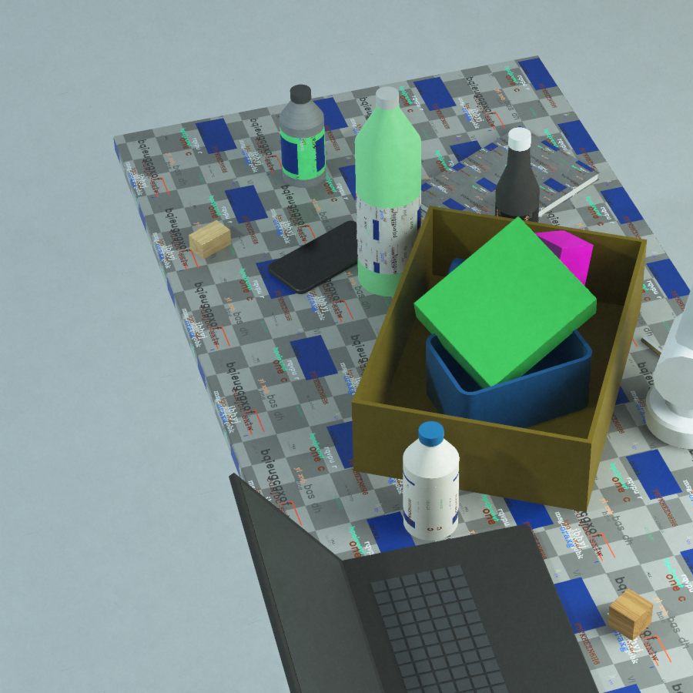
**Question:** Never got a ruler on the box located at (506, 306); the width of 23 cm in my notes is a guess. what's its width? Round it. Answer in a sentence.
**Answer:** The box located at (506, 306) has a width of 19 cm.

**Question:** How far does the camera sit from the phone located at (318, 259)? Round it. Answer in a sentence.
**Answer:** The depth of the phone located at (318, 259) is 308 cm.

